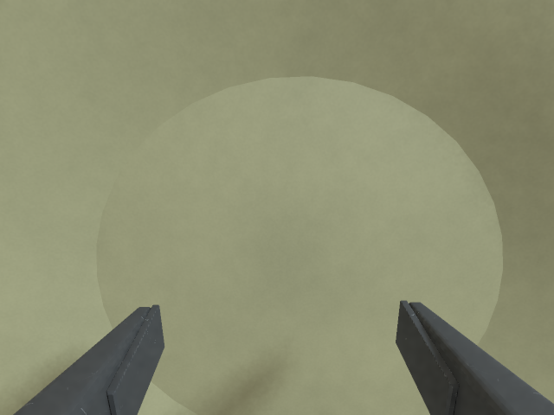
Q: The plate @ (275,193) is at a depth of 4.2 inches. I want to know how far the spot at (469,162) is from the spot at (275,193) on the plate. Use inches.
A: 2.1
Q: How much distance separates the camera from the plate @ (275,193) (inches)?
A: 4.2
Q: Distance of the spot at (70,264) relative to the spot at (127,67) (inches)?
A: 2.5
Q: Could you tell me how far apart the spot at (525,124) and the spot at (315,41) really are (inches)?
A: 2.3
